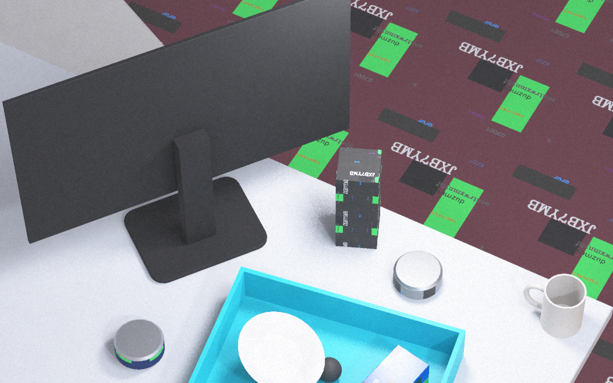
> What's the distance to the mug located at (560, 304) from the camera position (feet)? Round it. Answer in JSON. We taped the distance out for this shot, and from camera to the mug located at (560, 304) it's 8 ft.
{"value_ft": 8}
